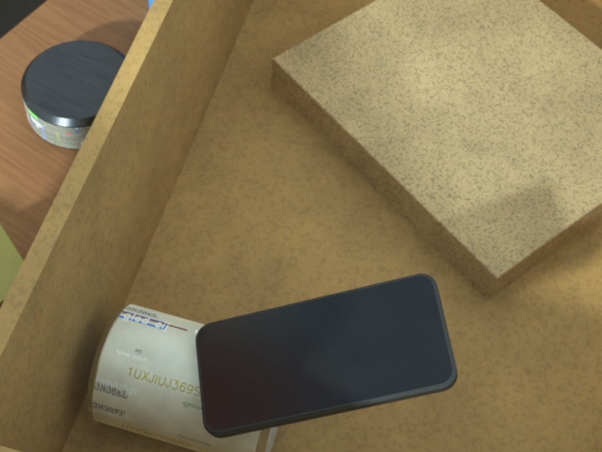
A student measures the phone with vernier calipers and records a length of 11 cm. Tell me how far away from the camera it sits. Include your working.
True size ≈ 11.0 cm (given)
Edge pixels: (199, 386), (447, 328)
Size in pixels = √((447 − 199)² + (386 − 328)²) = 255 px
Focal length ≈ 1020 px
Distance from the camera = focal length × true size / size in pixels = 1020 × 11.0 / 255 = 44.0 cm
